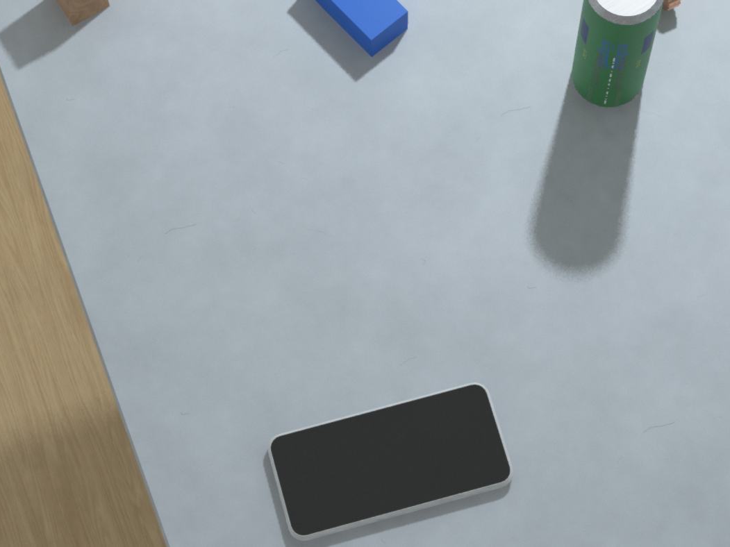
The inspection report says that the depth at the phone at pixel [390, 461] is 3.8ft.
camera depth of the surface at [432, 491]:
3.8ft
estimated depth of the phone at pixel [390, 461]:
3.8ft
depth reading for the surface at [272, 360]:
3.9ft
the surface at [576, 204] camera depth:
4ft
